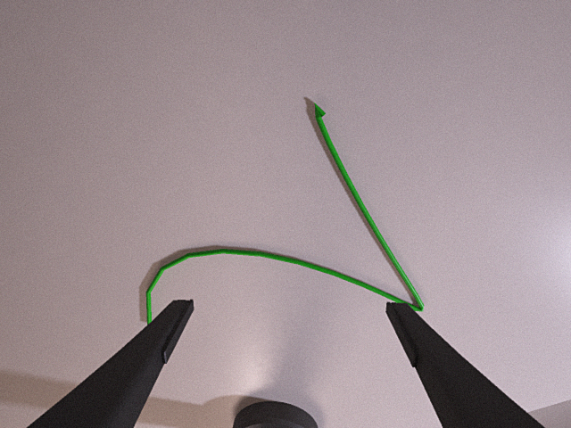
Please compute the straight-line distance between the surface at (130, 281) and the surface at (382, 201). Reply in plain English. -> The straight-line distance between the surface at (130, 281) and the surface at (382, 201) is 21.3 cm.
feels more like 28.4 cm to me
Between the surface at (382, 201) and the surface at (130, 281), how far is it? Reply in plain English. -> Between the surface at (130, 281) and the surface at (382, 201), the distance is 21.3 cm.
